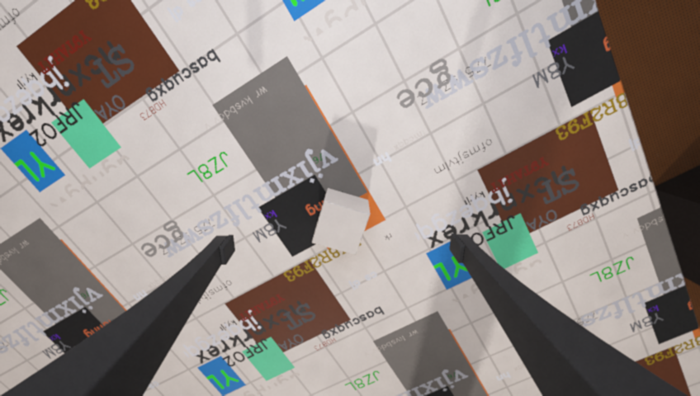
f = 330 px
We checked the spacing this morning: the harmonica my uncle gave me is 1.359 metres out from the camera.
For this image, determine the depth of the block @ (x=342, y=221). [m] 0.189
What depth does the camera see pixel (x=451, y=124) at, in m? 0.198
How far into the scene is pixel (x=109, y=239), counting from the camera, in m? 0.223
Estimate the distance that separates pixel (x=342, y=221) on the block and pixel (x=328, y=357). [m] 0.127
